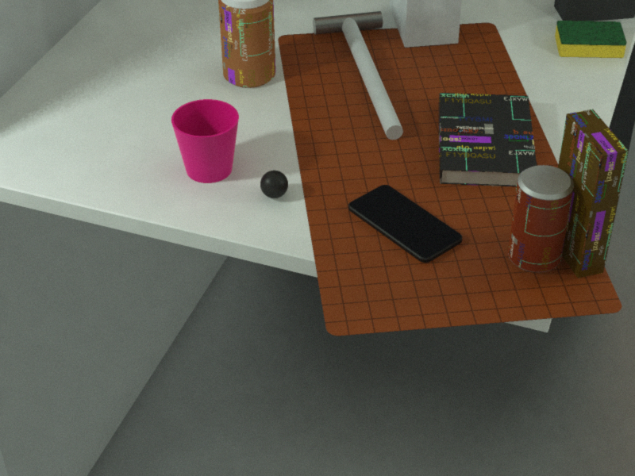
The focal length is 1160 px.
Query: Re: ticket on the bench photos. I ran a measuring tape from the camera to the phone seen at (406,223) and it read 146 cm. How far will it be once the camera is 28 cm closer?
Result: 118 cm
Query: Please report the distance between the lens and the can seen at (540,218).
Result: Approx. 134 cm
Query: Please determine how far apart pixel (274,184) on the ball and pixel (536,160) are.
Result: Approx. 35 cm
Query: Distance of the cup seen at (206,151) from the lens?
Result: Approx. 149 cm
